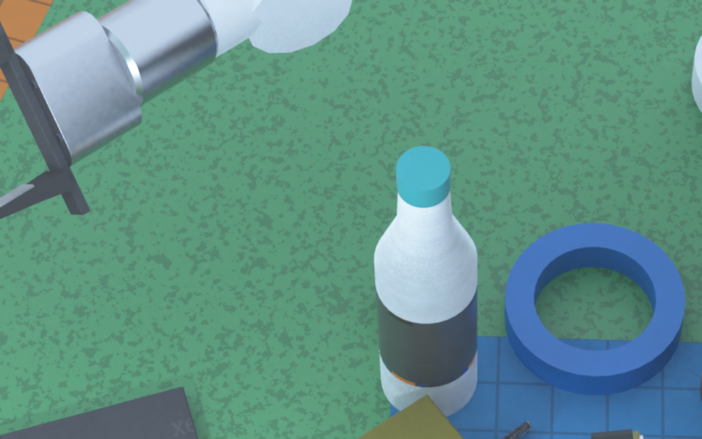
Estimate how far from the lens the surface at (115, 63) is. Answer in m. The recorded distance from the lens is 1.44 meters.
1.44 meters
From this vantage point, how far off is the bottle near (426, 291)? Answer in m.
1.43 meters
